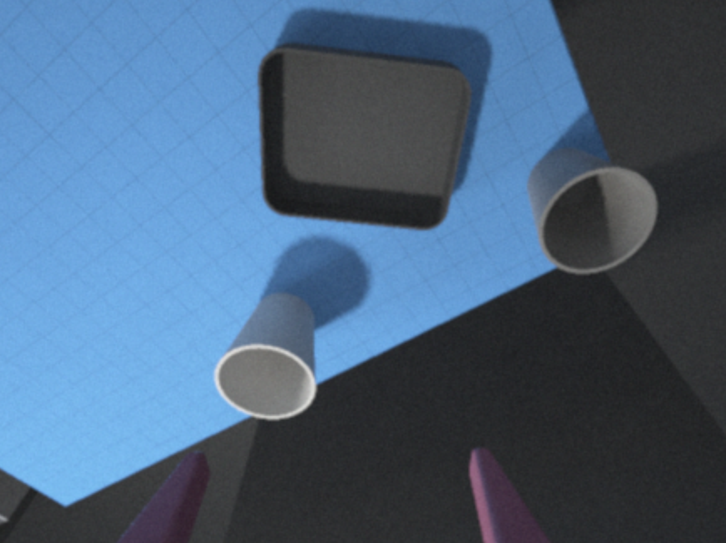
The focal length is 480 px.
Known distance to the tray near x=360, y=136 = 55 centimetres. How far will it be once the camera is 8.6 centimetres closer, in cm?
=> That comes to 46.4 centimetres.
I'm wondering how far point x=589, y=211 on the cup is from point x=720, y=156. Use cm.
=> 128.4 centimetres
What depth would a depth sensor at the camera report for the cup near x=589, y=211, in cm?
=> Depth: 55.4 centimetres.
